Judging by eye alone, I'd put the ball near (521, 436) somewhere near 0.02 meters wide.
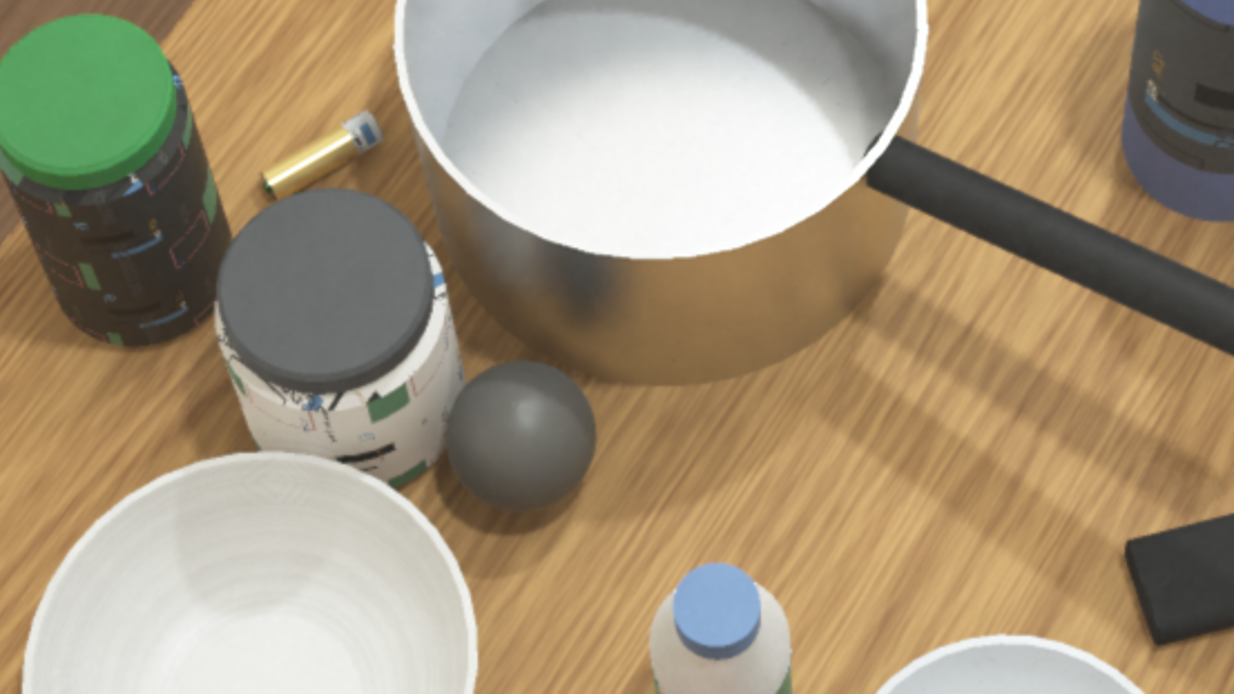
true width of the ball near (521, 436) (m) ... 0.05
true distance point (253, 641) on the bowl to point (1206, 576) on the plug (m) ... 0.35
